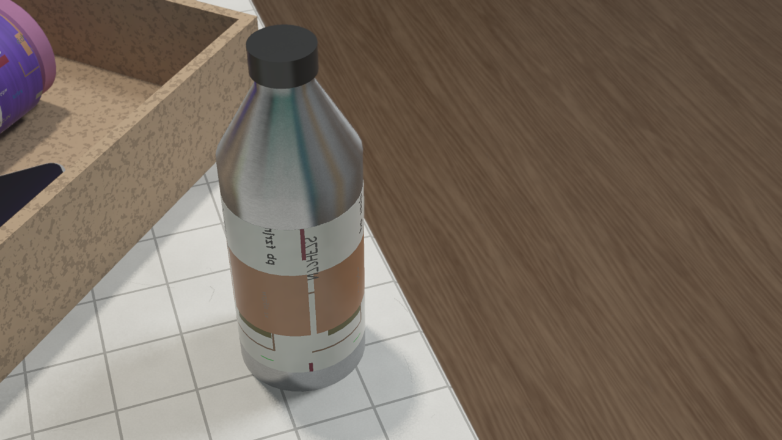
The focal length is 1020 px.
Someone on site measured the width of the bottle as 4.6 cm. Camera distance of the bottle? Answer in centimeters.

32.2

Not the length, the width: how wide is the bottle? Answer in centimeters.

4.6

